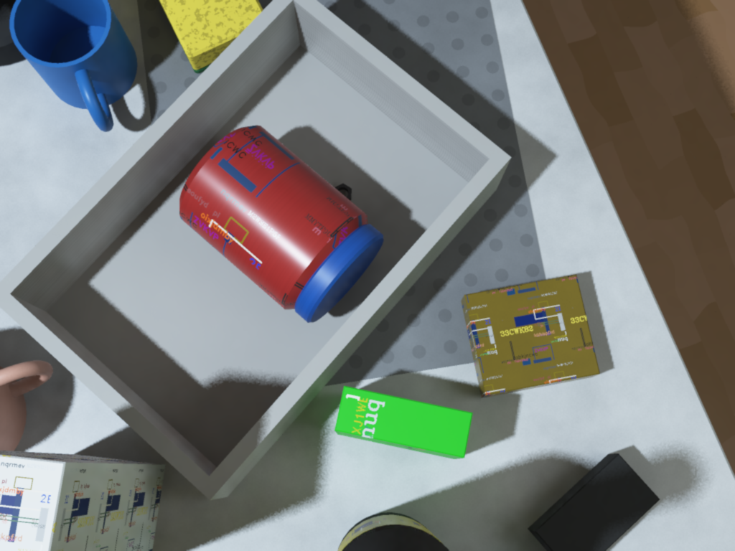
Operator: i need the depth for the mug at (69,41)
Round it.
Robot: 73 cm
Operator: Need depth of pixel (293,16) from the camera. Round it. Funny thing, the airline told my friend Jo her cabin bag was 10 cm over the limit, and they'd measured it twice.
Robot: 68 cm
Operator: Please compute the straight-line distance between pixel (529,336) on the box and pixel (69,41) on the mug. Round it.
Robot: 42 cm
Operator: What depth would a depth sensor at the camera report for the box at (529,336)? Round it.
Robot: 66 cm
